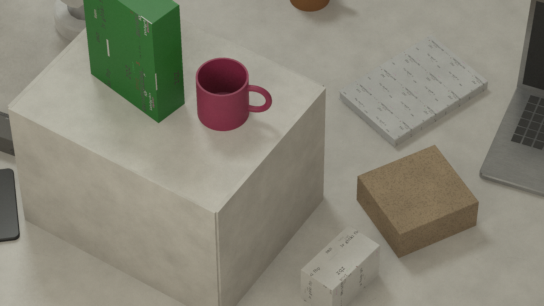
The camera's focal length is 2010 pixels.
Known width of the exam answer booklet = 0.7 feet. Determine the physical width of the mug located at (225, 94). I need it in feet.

0.3 feet.

